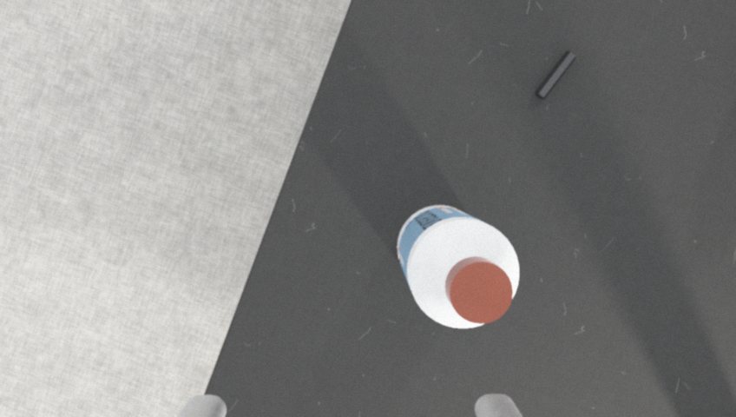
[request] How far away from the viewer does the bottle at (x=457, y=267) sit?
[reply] Depth: 23.8 centimeters.
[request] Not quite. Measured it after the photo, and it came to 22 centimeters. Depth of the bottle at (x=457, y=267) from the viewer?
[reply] That's given as 22 centimeters.
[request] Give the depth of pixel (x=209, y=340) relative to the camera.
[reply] That's 119.3 centimeters.
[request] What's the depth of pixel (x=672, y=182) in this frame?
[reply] The depth is 32.9 centimeters.
